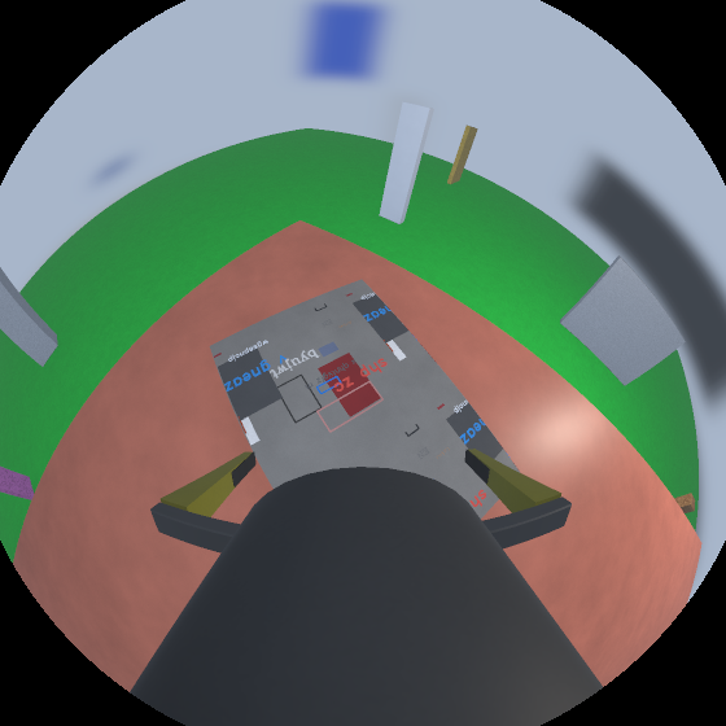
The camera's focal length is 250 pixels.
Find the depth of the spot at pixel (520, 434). about 18.7 cm
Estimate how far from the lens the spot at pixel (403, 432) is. about 15.9 cm
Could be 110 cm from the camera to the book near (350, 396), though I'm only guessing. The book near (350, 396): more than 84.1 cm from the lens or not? no
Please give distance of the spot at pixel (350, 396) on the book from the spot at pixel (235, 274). about 18.9 cm
